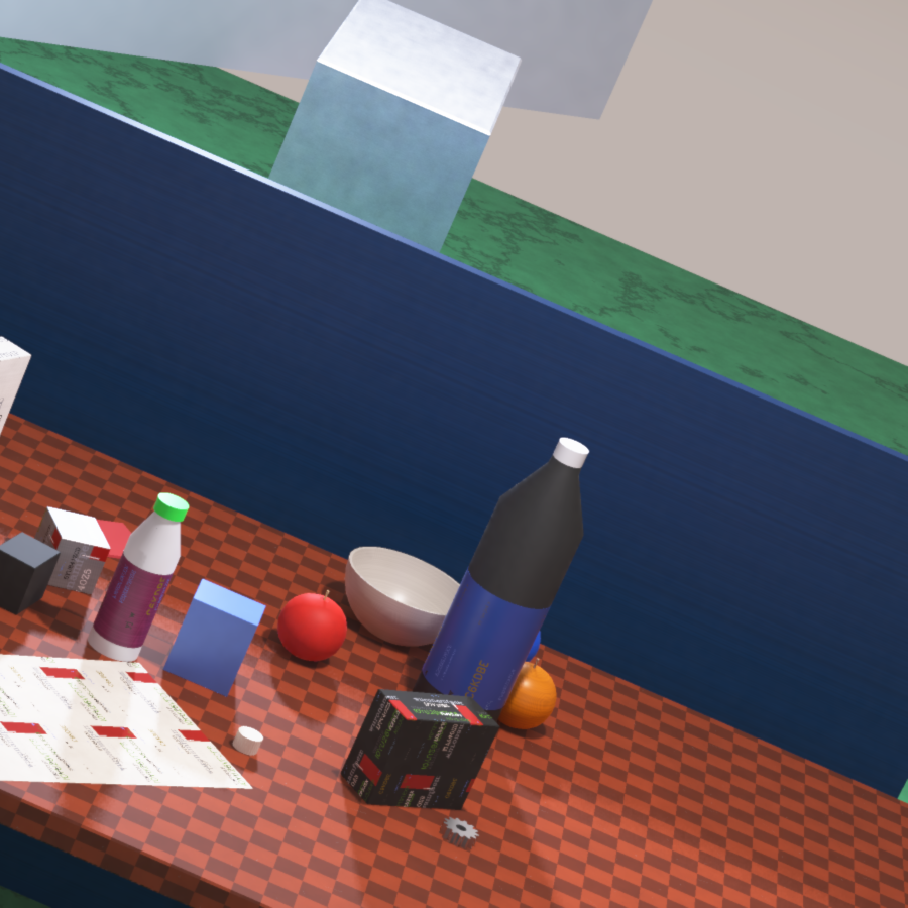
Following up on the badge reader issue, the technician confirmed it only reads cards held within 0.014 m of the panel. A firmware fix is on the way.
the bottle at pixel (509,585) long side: 0.27 m
